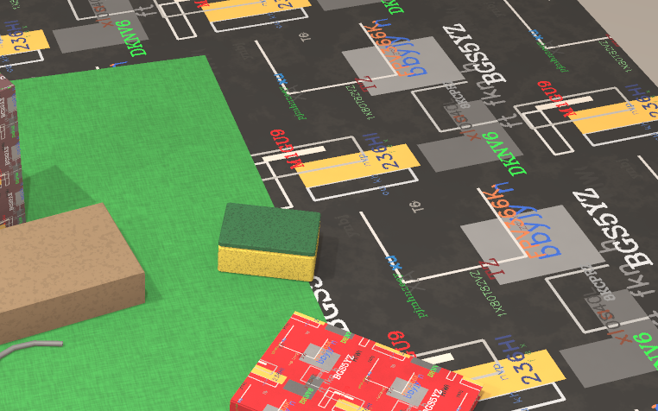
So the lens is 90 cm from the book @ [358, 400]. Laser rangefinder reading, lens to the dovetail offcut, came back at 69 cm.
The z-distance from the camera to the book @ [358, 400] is 90 cm.
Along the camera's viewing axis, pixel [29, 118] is 110 cm out.
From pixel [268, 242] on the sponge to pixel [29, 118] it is 24 cm.
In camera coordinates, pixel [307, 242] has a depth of 98 cm.
